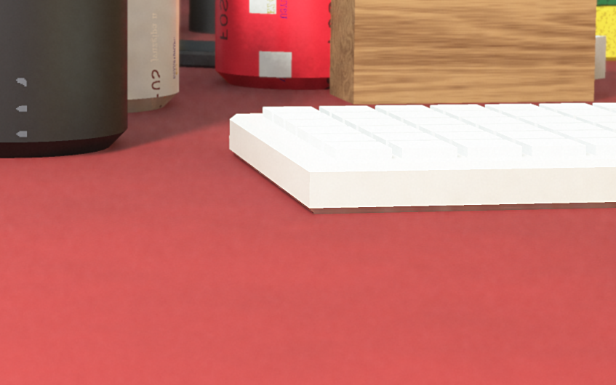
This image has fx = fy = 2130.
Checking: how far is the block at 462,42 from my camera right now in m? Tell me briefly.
Roughly 0.882 metres.
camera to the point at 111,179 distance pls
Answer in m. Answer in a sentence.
I'd estimate 0.651 metres.
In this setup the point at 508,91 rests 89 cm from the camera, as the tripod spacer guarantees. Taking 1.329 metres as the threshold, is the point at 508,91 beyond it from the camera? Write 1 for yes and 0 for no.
0
